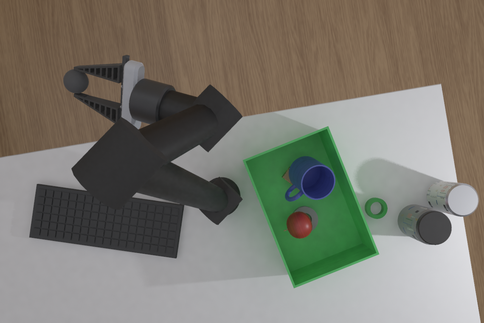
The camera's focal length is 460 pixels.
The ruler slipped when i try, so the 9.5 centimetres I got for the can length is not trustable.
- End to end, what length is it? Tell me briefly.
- I'd say 11.6 centimetres.
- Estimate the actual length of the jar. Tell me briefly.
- That's around 12.9 centimetres.
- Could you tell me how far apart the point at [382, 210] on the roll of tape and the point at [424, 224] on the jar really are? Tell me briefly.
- Around 12.8 centimetres, point to point.
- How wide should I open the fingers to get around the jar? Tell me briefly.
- 7.6 centimetres wide.
